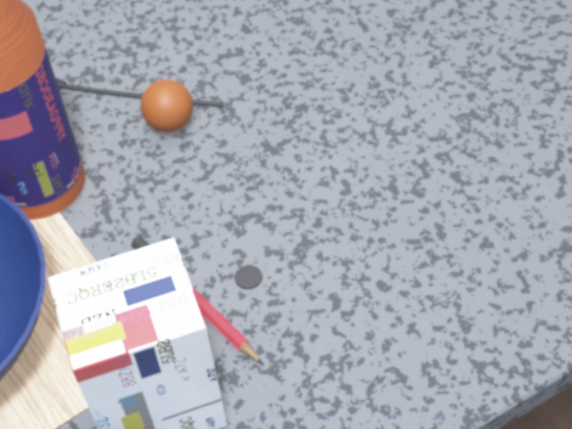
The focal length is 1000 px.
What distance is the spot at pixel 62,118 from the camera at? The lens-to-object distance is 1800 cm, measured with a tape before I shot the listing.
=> 1800 cm can't be right. It looks like about 68 cm.
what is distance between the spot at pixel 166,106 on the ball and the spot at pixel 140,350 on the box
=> 27 cm.
